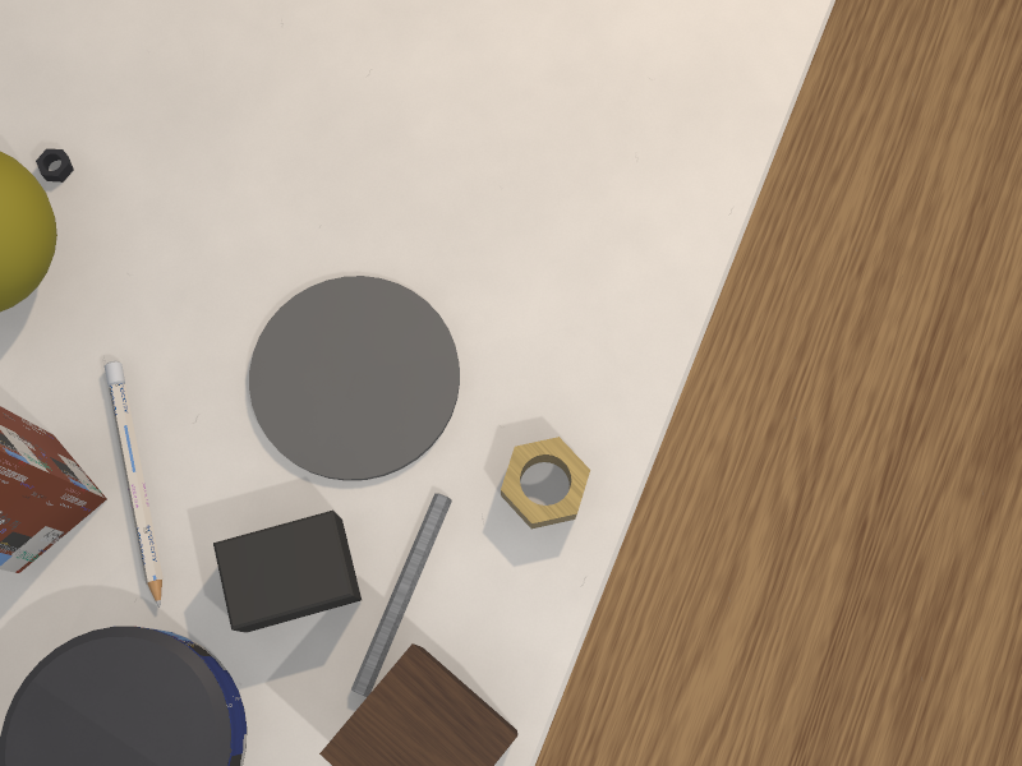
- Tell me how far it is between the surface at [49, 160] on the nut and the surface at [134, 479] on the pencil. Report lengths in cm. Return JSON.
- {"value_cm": 15.3}
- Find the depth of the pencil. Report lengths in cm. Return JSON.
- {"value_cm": 47.1}
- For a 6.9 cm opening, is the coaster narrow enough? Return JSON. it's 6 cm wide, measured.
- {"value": true}
